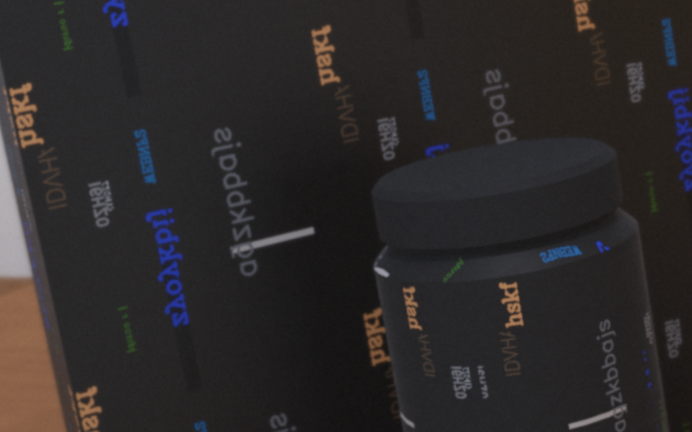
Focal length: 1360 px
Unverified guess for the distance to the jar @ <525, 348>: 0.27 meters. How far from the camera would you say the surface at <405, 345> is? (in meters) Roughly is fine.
Around 0.32 meters

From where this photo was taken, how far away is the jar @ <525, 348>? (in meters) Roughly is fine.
Around 0.3 meters

